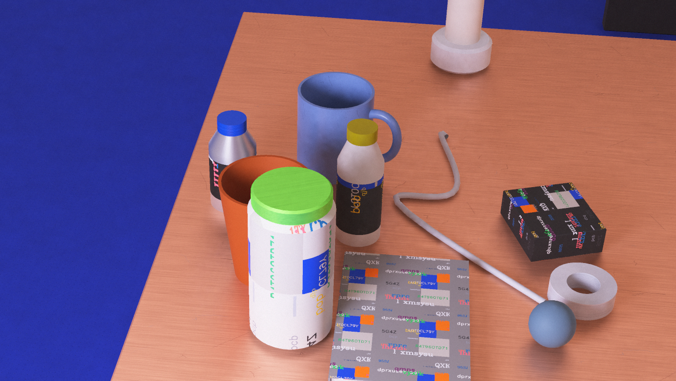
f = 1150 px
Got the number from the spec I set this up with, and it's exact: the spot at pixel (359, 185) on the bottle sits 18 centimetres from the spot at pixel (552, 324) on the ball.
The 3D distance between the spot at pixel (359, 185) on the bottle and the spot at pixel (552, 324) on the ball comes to 18 centimetres.
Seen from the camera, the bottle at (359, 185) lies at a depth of 86.9 centimetres.
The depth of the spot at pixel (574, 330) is 80 centimetres.
